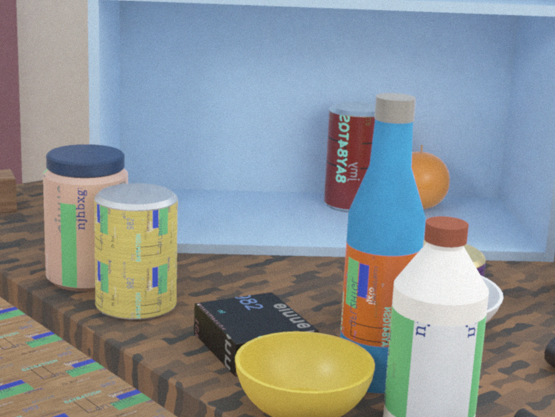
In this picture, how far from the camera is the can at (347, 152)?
approximately 1.207 m
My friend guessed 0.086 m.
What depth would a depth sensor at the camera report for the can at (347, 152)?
approximately 1.207 m
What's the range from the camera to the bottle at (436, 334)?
approximately 0.716 m
